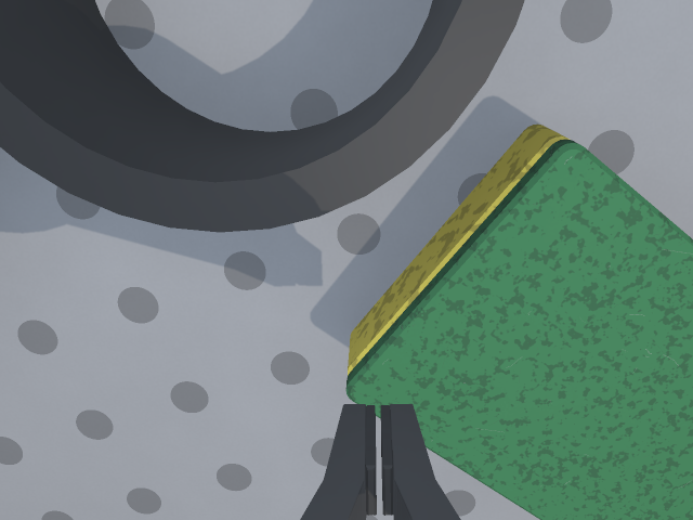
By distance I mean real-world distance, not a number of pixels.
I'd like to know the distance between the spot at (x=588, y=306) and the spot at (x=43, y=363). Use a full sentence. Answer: The 3D distance between the spot at (x=588, y=306) and the spot at (x=43, y=363) comes to 5.7 inches.
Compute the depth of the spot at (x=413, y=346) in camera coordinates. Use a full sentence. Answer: The spot at (x=413, y=346) is at a depth of 4.6 inches.
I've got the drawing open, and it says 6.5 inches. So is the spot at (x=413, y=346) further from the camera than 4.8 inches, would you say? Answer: Yep
